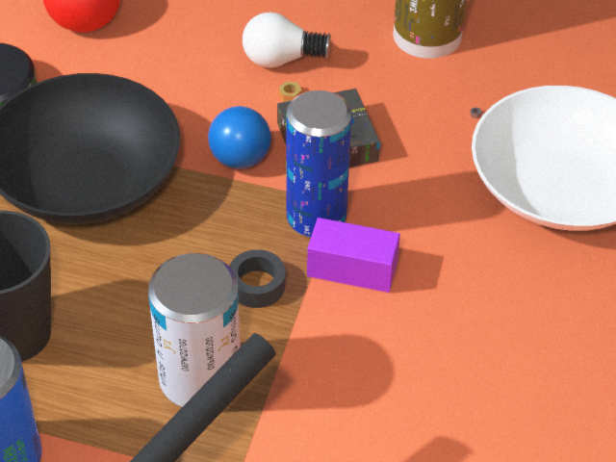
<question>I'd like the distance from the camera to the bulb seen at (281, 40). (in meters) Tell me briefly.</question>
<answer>Roughly 1.344 metres from the viewpoint.</answer>
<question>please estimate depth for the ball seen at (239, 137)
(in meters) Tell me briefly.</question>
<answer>About 1.249 metres from the camera.</answer>
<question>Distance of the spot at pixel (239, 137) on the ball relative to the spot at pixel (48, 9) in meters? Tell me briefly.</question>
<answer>Around 0.268 metres, point to point.</answer>
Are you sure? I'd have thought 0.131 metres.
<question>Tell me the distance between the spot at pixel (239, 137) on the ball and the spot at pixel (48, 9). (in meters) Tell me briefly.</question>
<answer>Around 0.268 metres, point to point.</answer>
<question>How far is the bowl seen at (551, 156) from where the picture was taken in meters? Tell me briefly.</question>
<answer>Approximately 1.301 metres.</answer>
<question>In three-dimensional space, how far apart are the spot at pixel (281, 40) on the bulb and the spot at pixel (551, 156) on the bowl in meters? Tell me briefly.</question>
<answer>~0.276 metres</answer>
